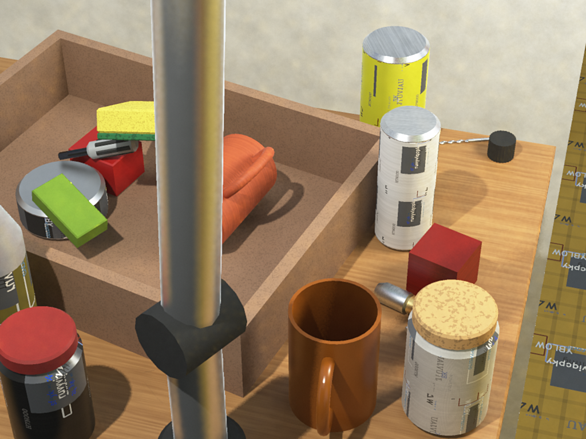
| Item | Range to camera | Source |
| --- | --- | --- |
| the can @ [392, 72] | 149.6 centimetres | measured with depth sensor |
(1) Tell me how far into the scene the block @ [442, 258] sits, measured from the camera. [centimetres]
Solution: around 134.9 centimetres
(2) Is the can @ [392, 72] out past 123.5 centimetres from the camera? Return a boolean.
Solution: true
